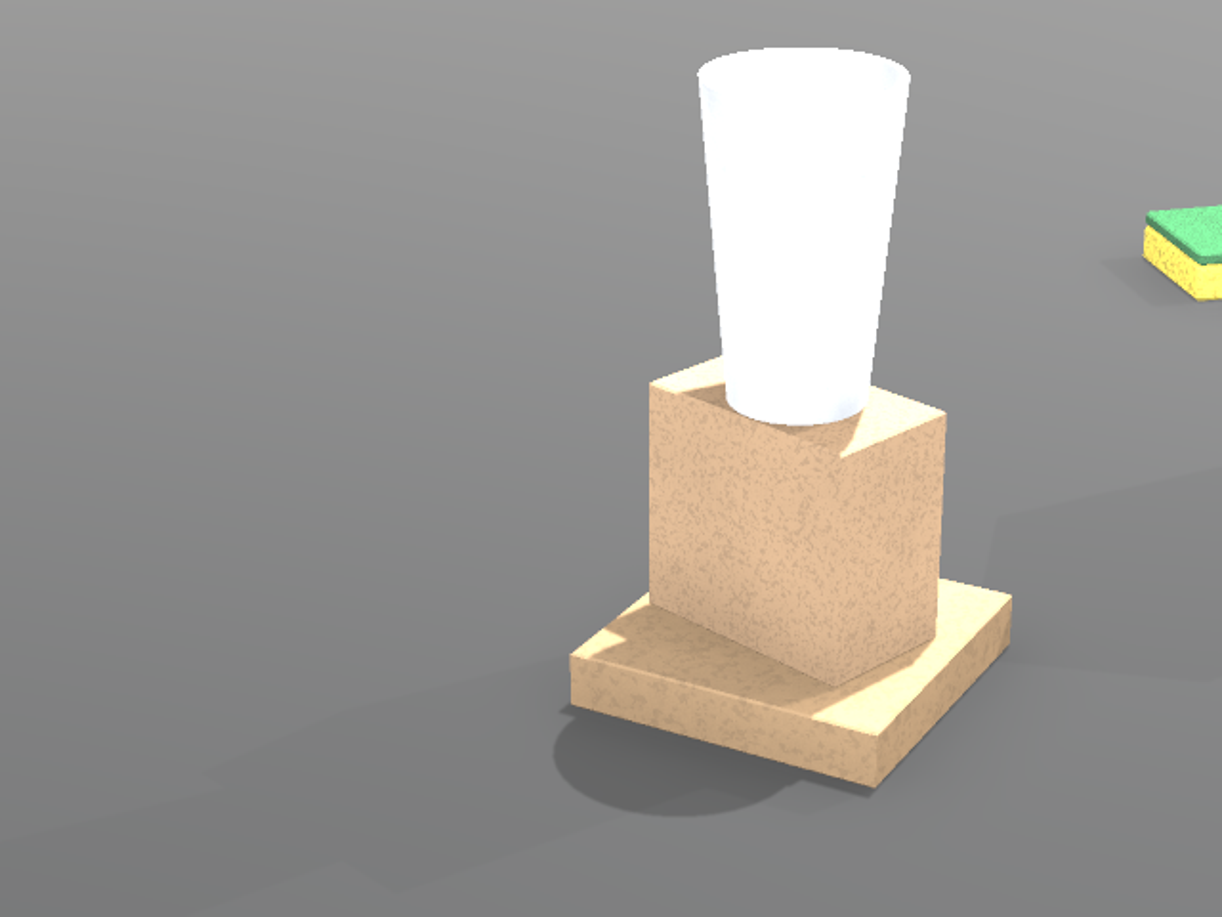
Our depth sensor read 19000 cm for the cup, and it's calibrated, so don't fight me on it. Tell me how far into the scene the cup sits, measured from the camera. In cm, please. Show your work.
19000 cm can't be right, so I'll go by the picture.
True size ≈ 5.5 cm
Edges: (713, 236), (888, 236)
Size in pixels = 888 - 713 = 175 px
Focal length ≈ 2660 px
Depth = focal length · true size / size in pixels = 2660 · 5.5 / 175 = 83.6 cm
